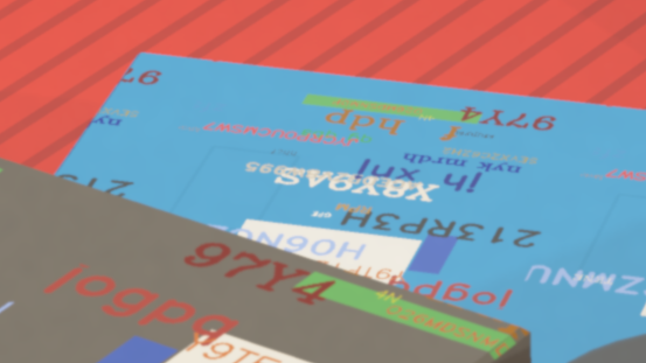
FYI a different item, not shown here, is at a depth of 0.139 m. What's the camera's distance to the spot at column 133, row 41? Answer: 0.836 m
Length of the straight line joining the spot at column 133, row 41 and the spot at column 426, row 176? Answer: 0.101 m
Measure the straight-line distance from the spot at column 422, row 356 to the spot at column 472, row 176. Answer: 0.117 m
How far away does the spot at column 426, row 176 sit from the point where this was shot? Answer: 0.746 m
